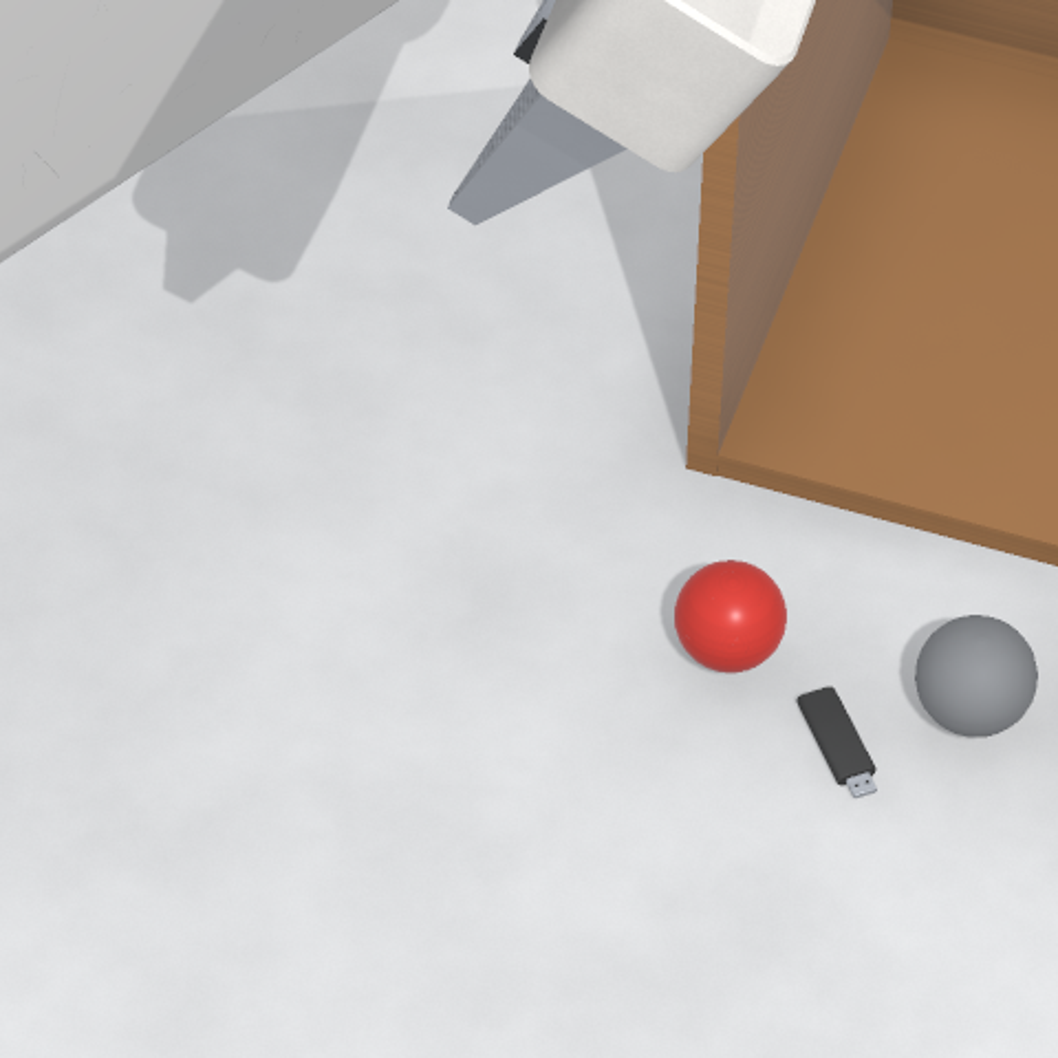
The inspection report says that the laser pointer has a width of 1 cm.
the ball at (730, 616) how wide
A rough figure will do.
Looks like 4 cm.
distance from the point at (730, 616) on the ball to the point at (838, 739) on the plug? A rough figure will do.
5 cm
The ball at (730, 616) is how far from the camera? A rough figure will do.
Roughly 129 cm from the viewpoint.
